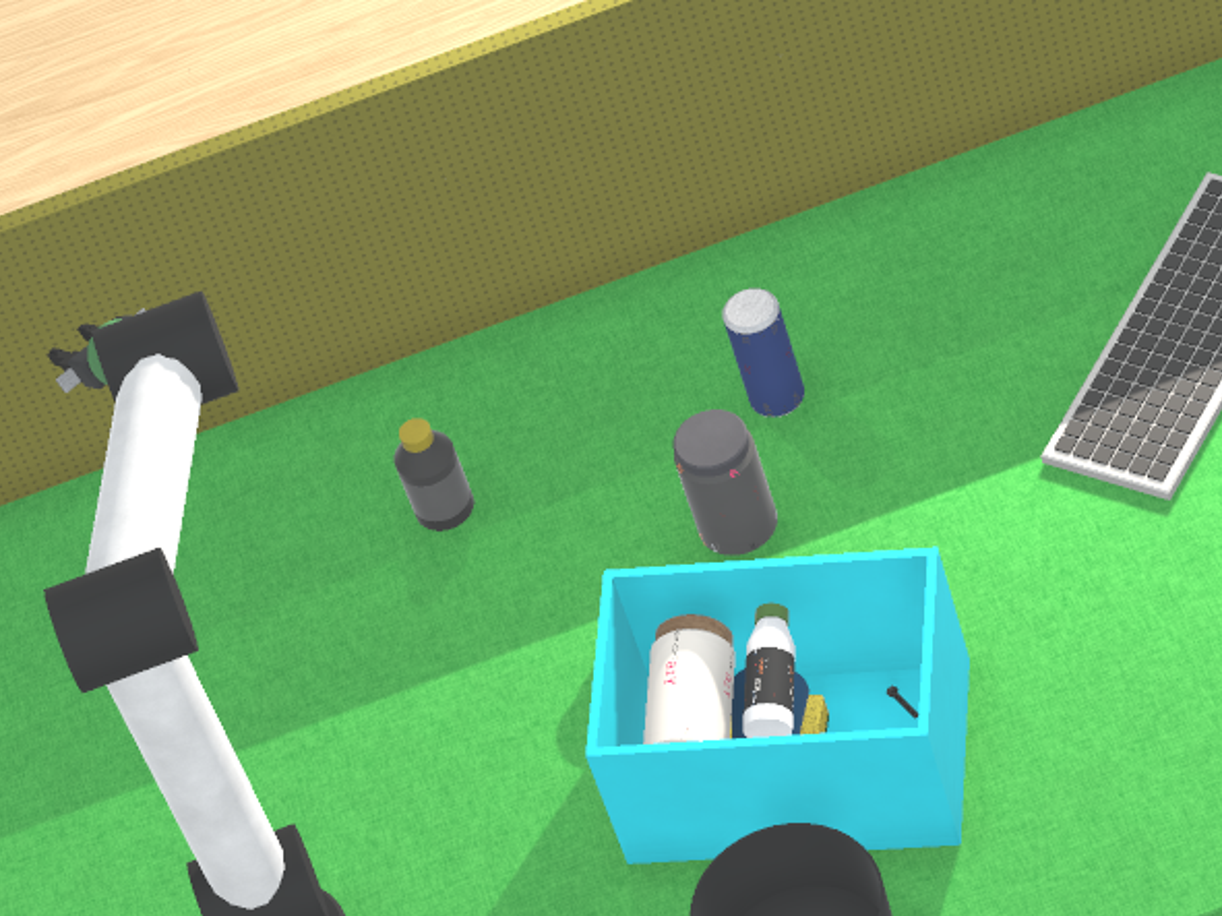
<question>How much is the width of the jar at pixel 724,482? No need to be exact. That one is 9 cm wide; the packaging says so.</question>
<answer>9 cm.</answer>
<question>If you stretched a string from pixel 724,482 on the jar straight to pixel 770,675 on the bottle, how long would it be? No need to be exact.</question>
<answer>32 cm.</answer>
